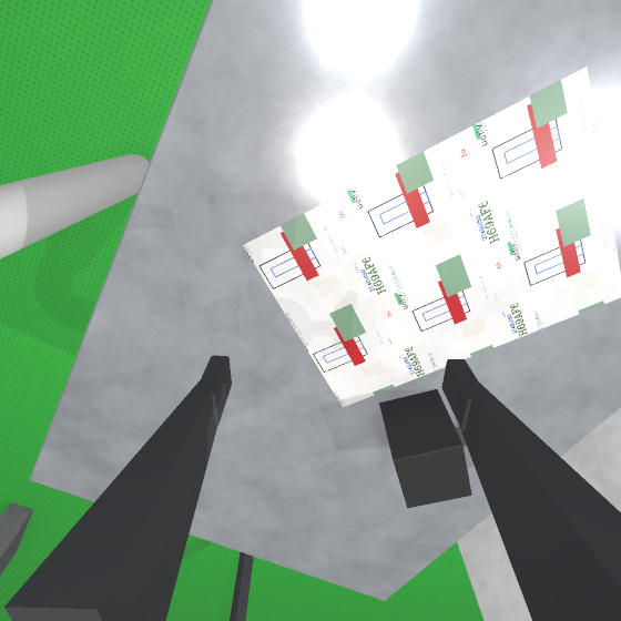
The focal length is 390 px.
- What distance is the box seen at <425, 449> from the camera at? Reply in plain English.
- Its depth is about 35.9 cm.
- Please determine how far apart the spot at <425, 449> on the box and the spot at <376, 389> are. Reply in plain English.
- Just about 8.4 cm.
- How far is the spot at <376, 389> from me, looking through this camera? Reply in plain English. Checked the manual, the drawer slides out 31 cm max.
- Roughly 42.3 cm.
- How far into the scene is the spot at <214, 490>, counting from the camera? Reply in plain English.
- That's 49.5 cm.
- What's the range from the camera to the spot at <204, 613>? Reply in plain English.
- Roughly 198.3 cm.
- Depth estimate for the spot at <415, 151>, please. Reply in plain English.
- Approximately 31.4 cm.
